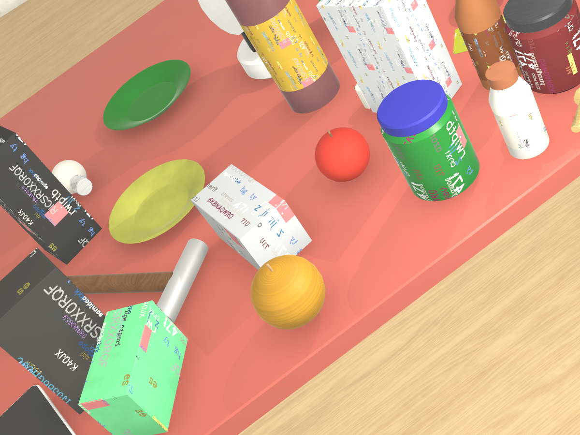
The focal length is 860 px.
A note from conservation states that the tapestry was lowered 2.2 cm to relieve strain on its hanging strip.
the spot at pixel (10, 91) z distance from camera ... 351.5 cm
